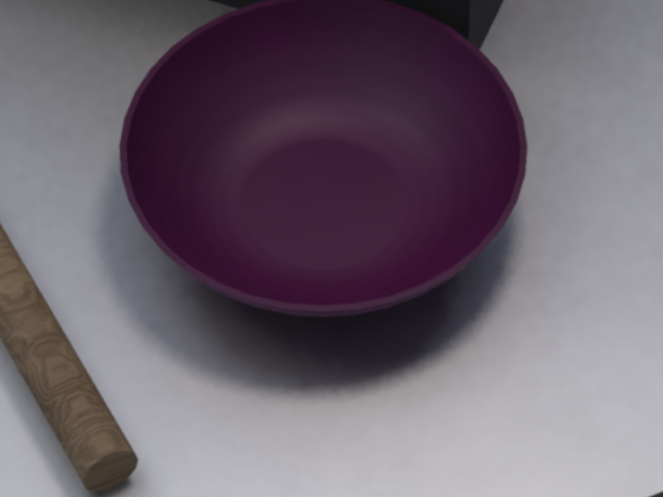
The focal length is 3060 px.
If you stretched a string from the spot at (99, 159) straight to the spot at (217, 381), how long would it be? approximately 0.4ft
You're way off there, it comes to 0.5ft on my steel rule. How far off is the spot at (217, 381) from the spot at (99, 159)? 0.5ft
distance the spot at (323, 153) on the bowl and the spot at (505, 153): approximately 0.3ft
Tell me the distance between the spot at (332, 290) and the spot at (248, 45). approximately 0.5ft
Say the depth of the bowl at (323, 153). approximately 5.1ft
